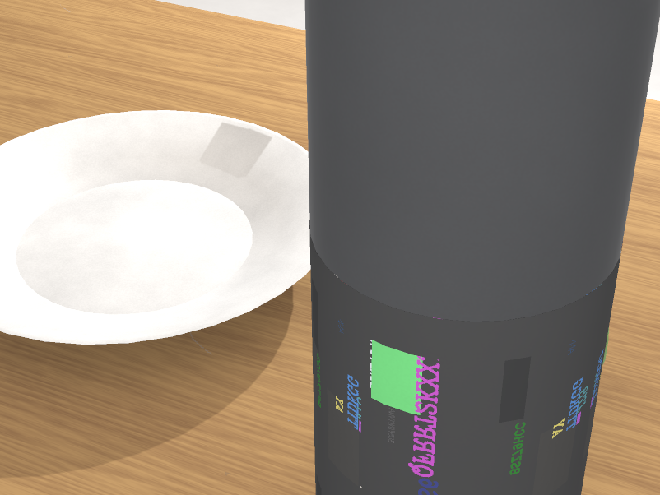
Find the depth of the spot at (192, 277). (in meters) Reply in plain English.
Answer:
0.554 m or so.
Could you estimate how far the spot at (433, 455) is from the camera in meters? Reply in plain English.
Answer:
It's 0.315 m away.
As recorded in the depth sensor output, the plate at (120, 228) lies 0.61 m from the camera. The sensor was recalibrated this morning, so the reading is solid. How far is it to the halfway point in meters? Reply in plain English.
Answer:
That comes to 0.305 m.
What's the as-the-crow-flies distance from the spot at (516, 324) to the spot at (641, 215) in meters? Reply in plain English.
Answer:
It comes to 0.35 m.
